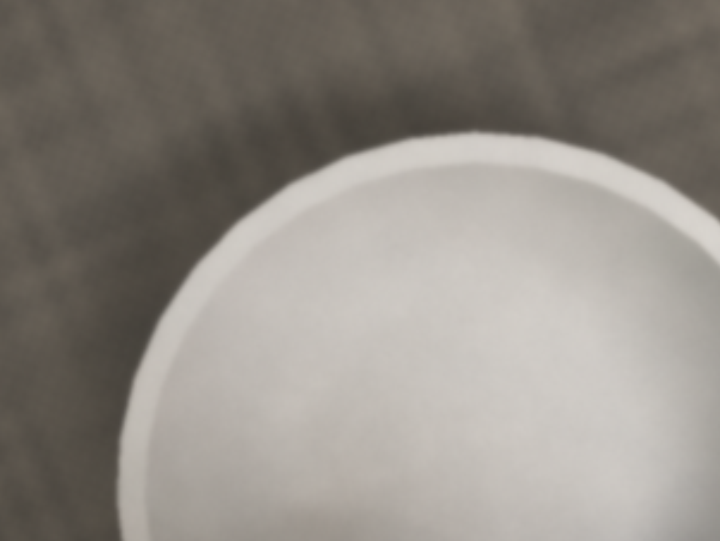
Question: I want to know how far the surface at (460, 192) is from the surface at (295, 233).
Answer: About 1.9 cm.

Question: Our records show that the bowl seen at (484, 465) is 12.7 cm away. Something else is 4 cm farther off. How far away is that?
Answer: 16.7 cm.

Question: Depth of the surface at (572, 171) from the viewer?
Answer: About 11 cm.

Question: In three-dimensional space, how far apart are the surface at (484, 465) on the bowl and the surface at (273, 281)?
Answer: About 3.4 cm.

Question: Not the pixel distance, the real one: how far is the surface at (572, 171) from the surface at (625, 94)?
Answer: About 2.3 cm.

